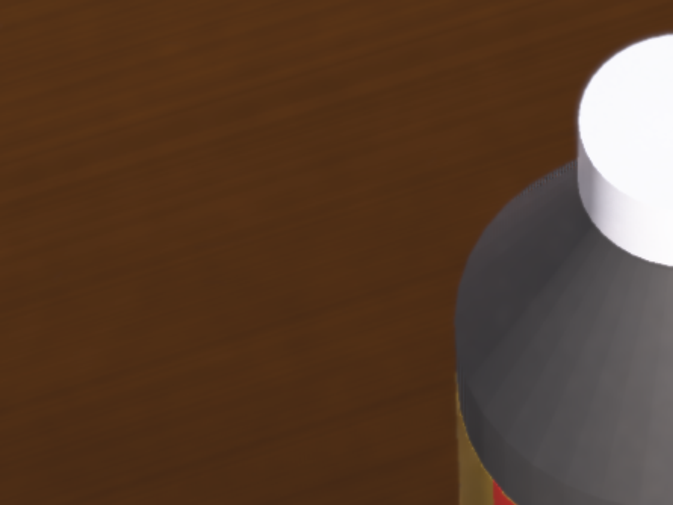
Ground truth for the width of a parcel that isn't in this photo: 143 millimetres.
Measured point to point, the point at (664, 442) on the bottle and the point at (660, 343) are 16 millimetres apart.
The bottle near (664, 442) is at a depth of 425 millimetres.
